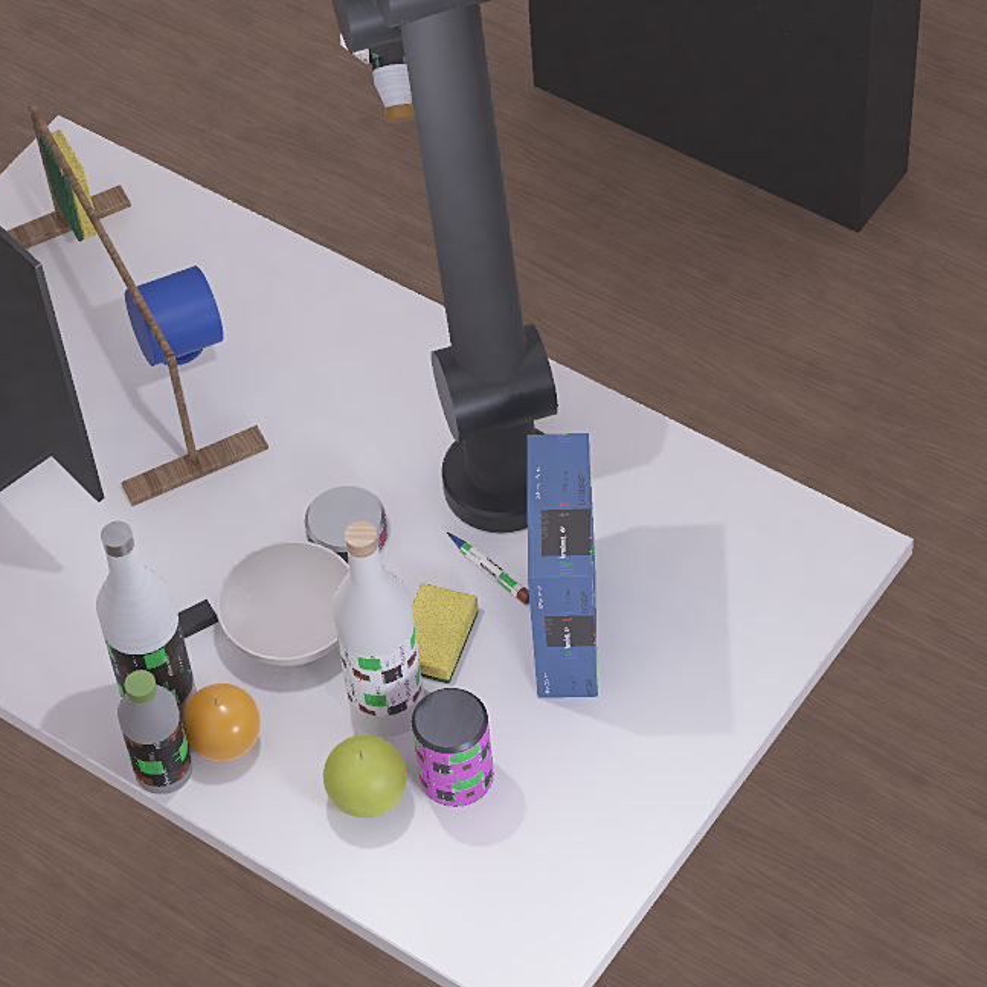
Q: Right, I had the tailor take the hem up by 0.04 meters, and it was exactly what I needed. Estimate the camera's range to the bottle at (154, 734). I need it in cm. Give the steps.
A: Actual span ≈ 5.8 cm
Endpoints: (123, 739), (181, 724)
Apparent span = sqrt((181 - 123)^2 + (739 - 724)^2) = 60 px
Focal length ≈ 3110 px
Distance from the camera = focal length * actual span / apparent span = 3110 * 5.8 / 60 = 300.6 cm
